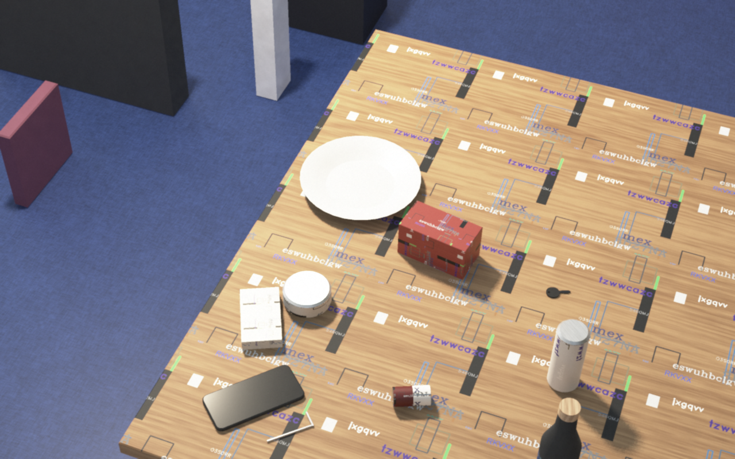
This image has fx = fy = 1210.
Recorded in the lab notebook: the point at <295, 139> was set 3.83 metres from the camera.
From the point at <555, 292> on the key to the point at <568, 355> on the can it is 0.24 metres.
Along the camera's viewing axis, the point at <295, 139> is 3.83 metres out.
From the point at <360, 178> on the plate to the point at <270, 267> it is 0.29 metres.
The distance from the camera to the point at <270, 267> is 2.21 metres.
